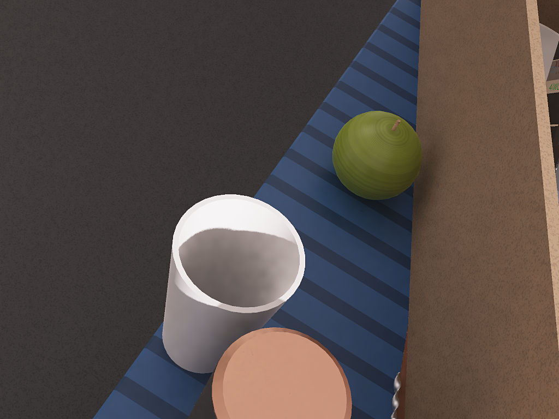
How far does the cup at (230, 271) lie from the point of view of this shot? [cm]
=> 44.6
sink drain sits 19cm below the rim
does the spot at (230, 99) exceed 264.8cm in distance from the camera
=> no
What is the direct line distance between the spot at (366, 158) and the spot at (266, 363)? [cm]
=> 22.4
